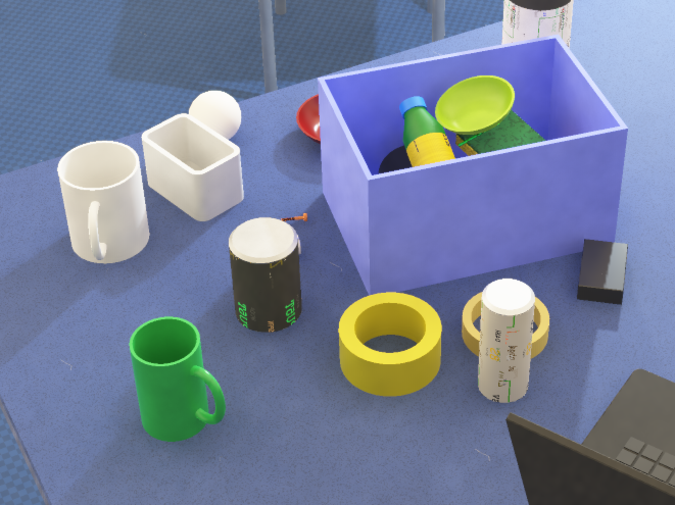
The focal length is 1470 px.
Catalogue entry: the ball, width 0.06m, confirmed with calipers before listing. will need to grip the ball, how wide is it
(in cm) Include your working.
True size ≈ 6.0 cm (your figure)
No estimate is needed, so the answer is 6.0 cm.
